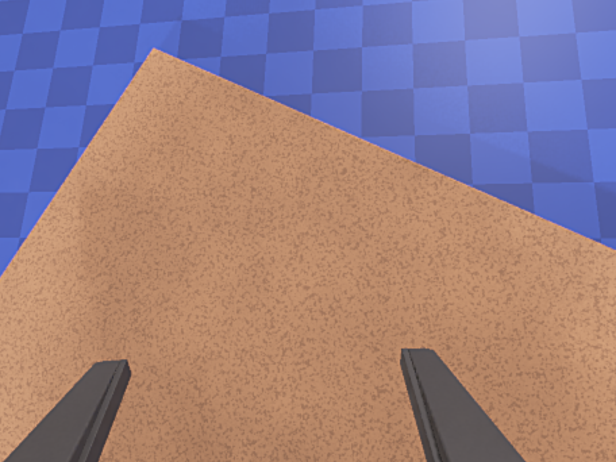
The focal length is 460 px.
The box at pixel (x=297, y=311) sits 0.162 m from the camera.
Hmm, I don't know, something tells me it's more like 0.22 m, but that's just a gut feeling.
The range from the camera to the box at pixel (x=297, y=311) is 0.162 m.
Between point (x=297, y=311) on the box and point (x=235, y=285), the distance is 0.025 m.
